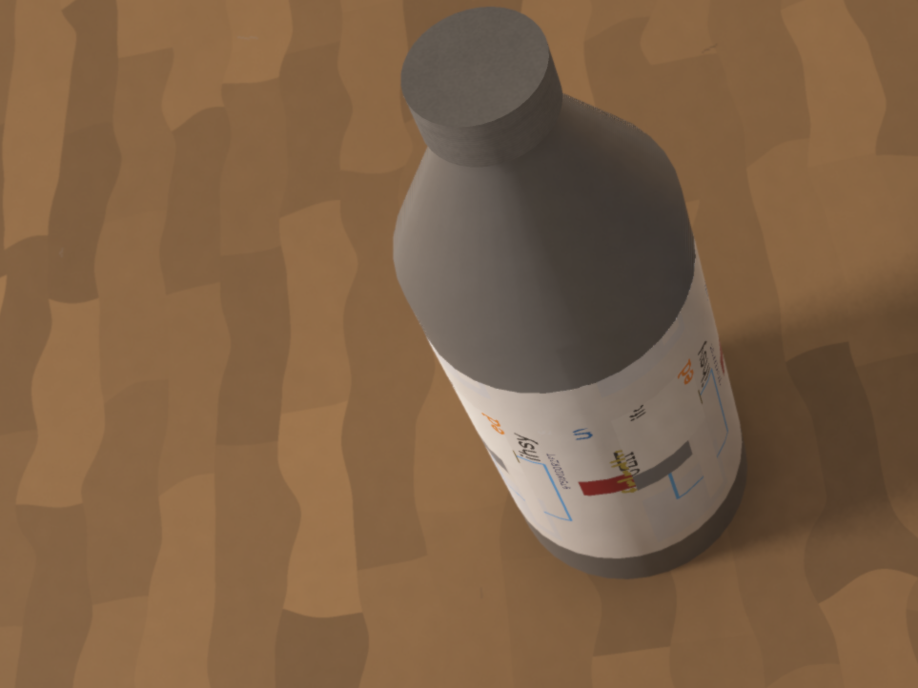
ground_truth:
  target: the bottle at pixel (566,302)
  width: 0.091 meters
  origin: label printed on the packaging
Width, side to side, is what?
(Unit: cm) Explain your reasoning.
Physical size ~ 9.1 cm (as stated)
So the width is 9.1 cm.
